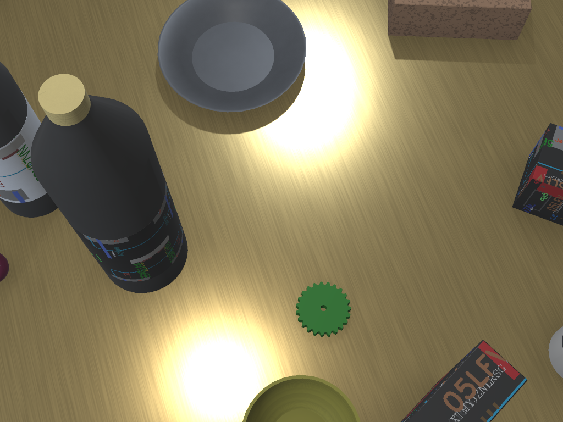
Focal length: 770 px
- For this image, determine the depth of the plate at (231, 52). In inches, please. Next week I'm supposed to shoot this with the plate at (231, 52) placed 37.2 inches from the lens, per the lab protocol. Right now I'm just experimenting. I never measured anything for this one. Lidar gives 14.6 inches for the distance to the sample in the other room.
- 34.2 inches
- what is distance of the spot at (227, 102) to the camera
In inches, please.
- 32.8 inches
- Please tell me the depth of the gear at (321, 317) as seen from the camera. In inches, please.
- 29.4 inches
